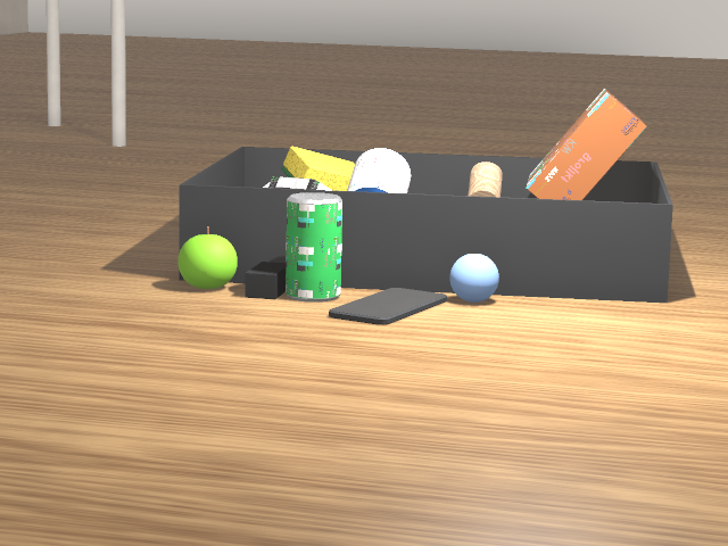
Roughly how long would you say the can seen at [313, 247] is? The longest visible dimension of the can seen at [313, 247] is 0.13 meters.
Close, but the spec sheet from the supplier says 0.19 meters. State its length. The longest visible dimension of the can seen at [313, 247] is 0.19 meters.
